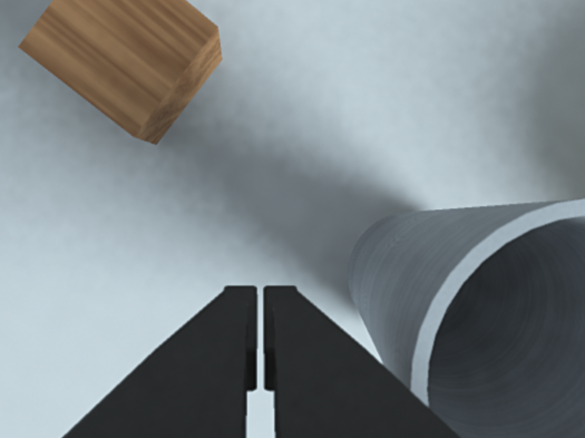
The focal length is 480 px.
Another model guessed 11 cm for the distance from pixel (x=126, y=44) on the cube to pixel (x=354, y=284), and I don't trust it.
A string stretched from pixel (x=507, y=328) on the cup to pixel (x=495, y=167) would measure 6.2 cm.
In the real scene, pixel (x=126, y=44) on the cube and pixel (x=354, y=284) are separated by 10.1 cm, point to point.
